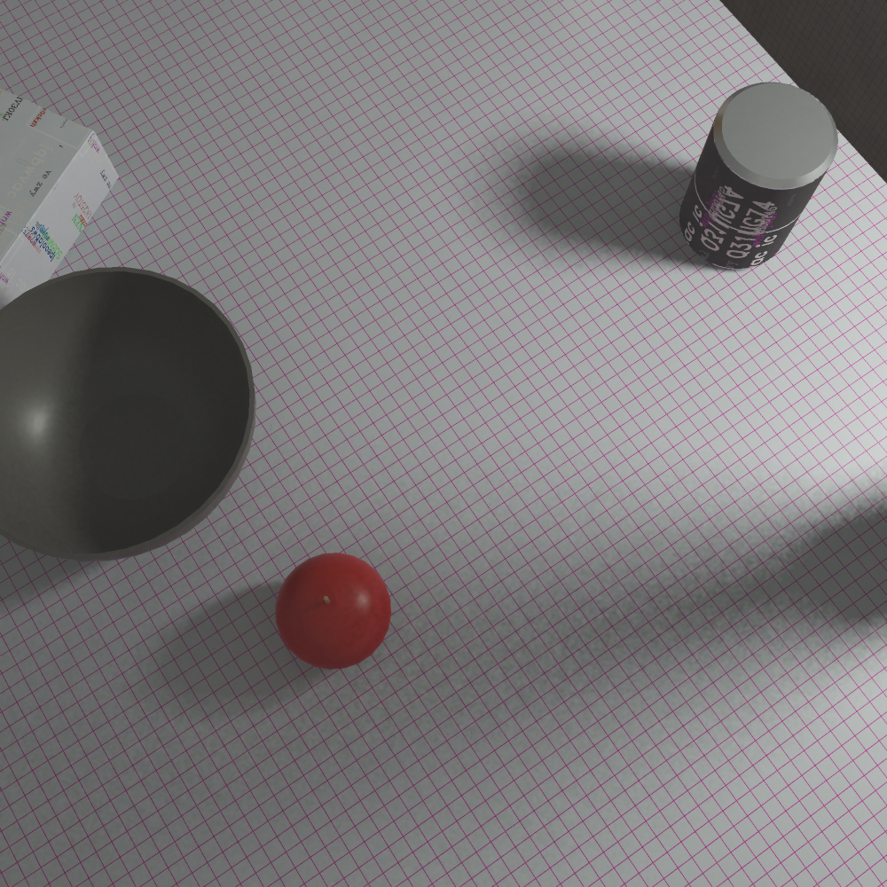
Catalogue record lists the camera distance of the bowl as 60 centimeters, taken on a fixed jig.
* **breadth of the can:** 6.2 centimeters
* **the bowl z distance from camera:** 60 centimeters
